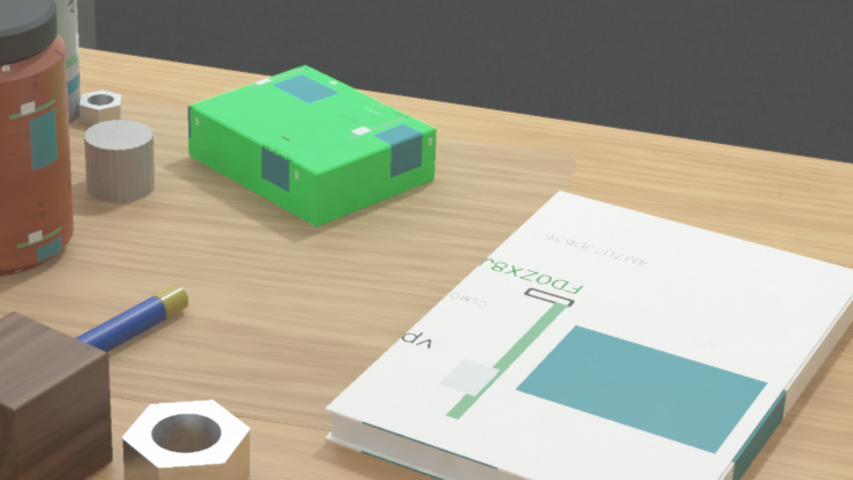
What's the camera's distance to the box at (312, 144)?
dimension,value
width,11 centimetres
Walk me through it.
Physical size: about 11.0 cm (your figure)
Opposite edges: (210, 97), (404, 191)
Size in the image = sqrt((404 - 210)^2 + (191 - 97)^2) = 216 px
Focal length: about 2050 px
Depth = focal length * physical size / size in the image = 2050 * 11.0 / 216 = 104.4 cm
